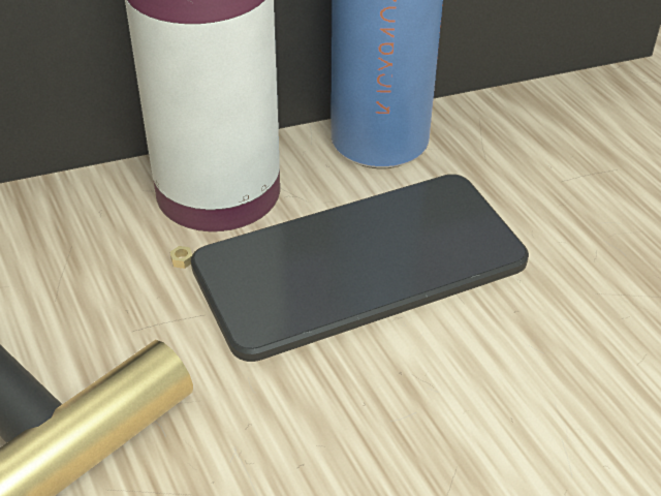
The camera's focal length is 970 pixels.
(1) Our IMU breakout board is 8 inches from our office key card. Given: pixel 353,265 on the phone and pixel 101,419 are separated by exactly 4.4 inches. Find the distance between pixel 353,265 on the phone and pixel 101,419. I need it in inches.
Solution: 4.4 inches
